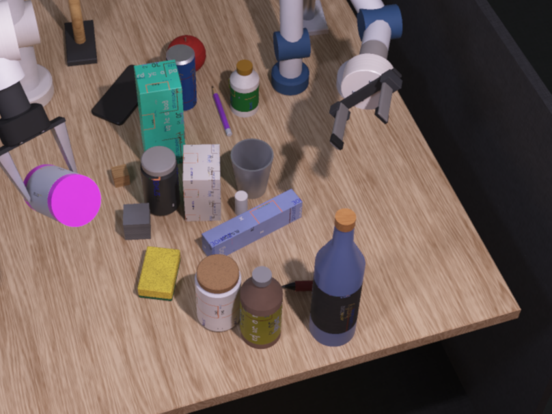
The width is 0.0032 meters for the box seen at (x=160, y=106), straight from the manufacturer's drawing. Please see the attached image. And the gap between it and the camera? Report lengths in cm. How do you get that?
0.0032 meters can't be right, so I'll go by the picture.
Real size ≈ 7.5 cm
Endpoints: (140, 115), (182, 111)
Size in the image = √((182 - 140)² + (115 - 111)²) = 42 px
Focal length ≈ 1090 px
Depth = focal length · real size / size in the image = 1090 · 7.5 / 42 = 194.6 cm
